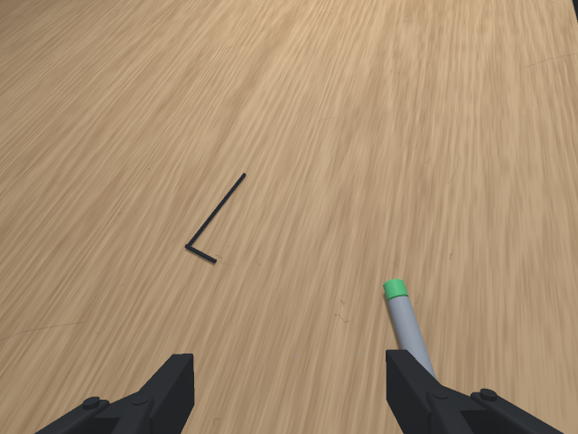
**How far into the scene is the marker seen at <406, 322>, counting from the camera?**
~175 millimetres

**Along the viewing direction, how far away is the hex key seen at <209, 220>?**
~245 millimetres

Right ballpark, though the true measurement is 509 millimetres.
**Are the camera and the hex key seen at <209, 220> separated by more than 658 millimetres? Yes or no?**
no

